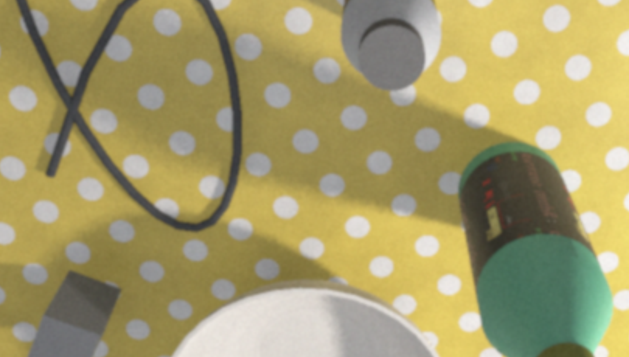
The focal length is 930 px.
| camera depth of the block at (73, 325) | 567 millimetres |
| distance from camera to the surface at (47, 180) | 587 millimetres |
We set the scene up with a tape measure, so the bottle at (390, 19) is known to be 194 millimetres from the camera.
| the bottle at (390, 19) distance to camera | 194 millimetres |
